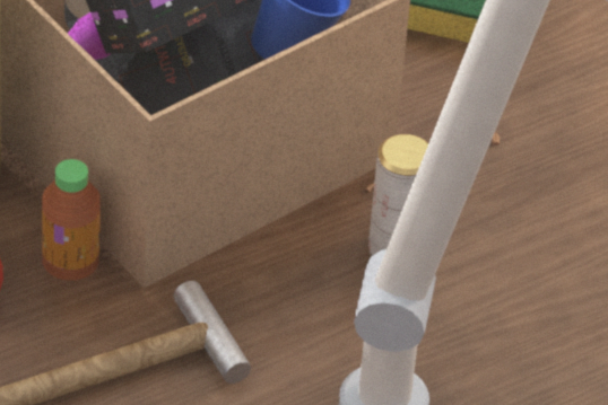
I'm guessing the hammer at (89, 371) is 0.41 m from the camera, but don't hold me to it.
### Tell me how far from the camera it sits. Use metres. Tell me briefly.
It's roughly 3.14 m from the lens.

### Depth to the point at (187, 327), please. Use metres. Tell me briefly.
Depth: 3.18 m.

